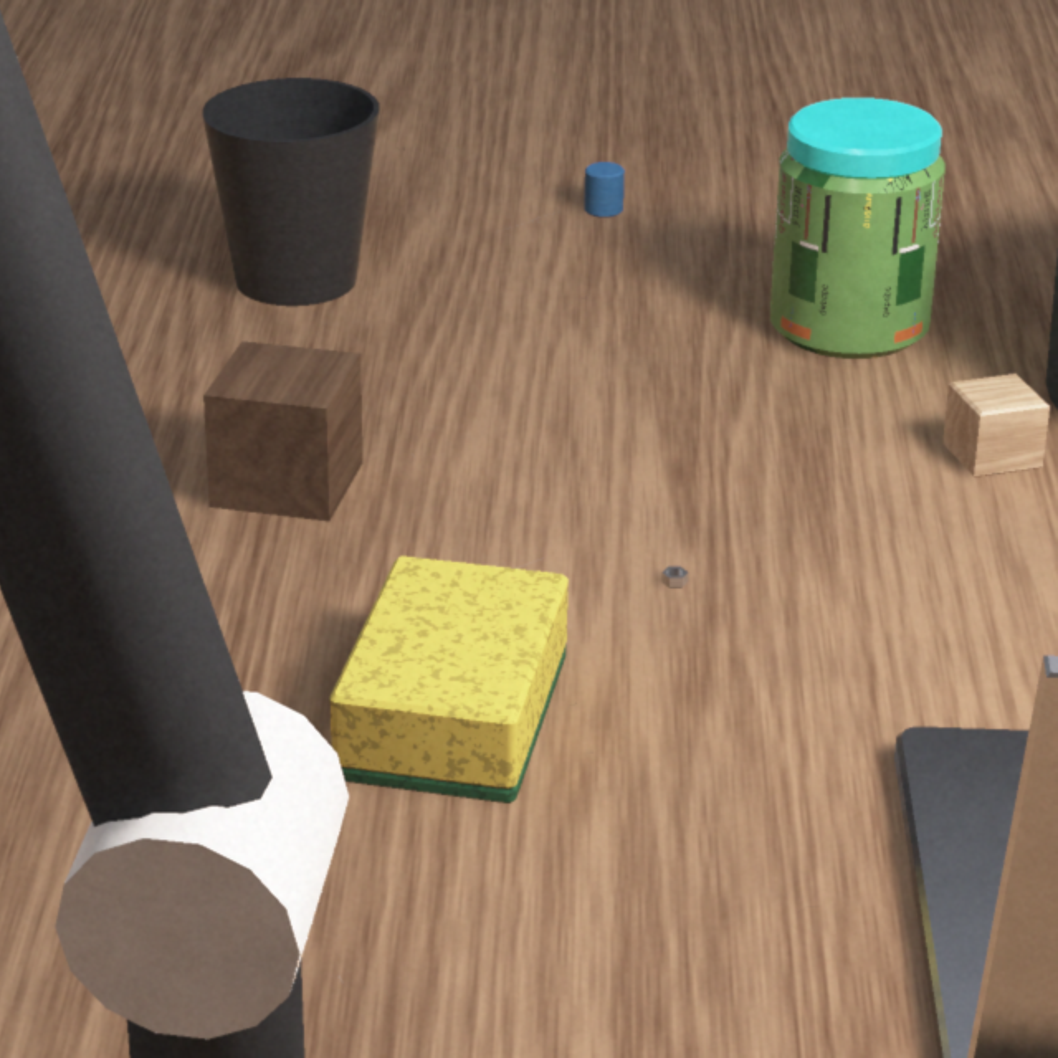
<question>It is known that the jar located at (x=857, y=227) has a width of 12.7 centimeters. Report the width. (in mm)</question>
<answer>127 millimetres</answer>
